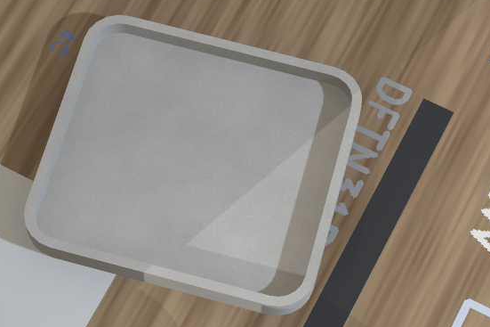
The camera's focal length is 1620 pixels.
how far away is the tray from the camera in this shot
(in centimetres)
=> 65.2 centimeters
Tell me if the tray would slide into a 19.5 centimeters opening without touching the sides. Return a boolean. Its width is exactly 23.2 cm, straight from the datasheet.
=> False
